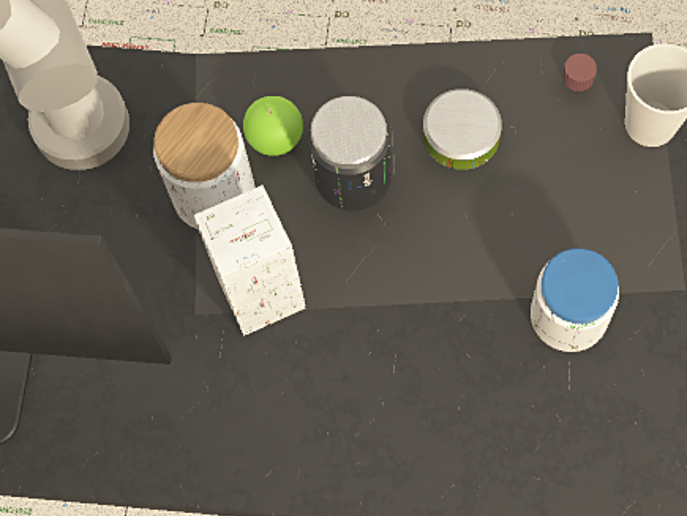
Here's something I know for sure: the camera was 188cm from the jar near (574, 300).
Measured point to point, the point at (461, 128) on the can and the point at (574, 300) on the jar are 35cm apart.
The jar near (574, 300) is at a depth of 188cm.
